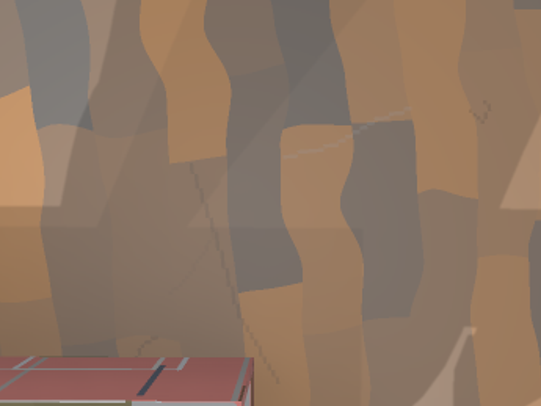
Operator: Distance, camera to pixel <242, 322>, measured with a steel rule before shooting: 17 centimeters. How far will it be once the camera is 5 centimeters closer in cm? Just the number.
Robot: 12
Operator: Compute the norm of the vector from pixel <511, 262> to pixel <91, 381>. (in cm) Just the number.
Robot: 9
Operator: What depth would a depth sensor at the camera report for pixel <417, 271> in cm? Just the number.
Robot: 17
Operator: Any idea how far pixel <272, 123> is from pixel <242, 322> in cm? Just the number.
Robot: 5
